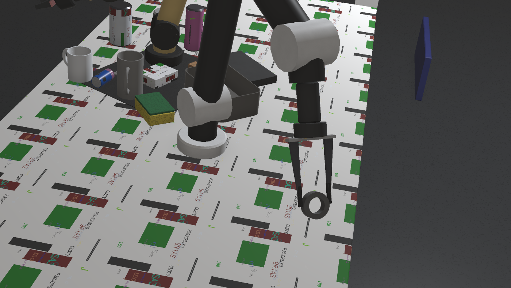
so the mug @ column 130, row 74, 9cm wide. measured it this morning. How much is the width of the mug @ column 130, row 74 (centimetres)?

9

